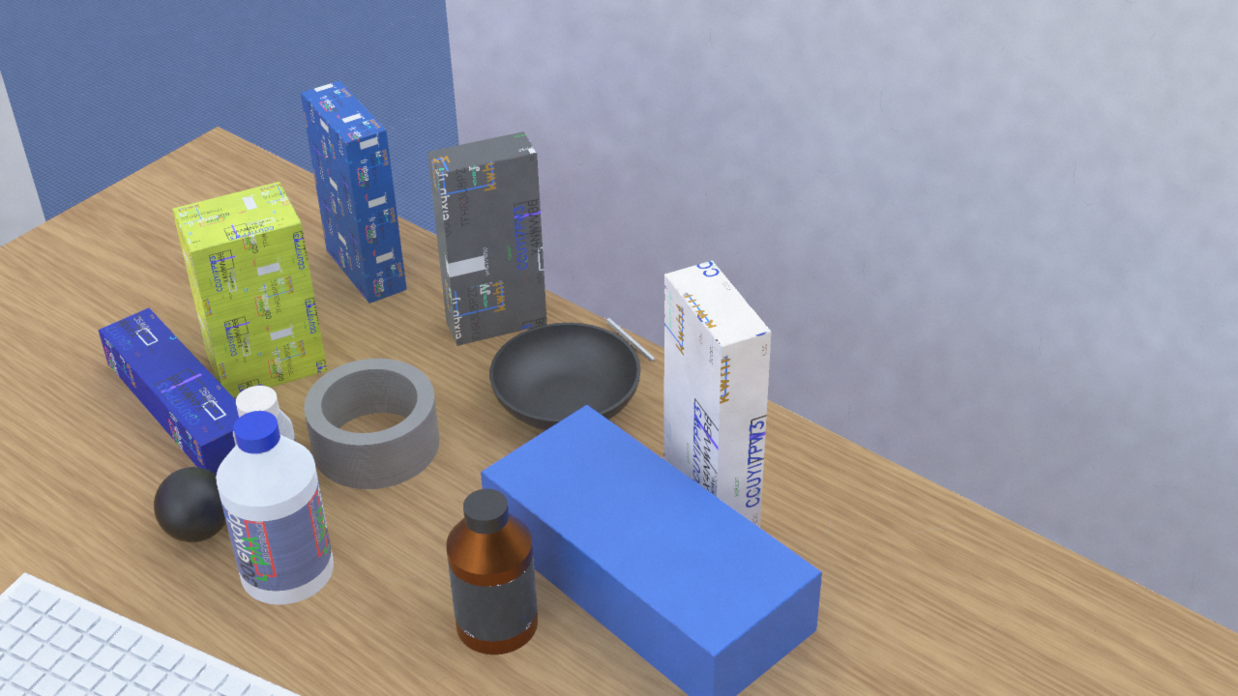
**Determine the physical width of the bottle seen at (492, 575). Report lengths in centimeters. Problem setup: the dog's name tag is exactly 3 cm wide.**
6

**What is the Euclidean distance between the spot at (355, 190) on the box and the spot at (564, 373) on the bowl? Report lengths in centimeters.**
24

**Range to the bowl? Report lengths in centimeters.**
136

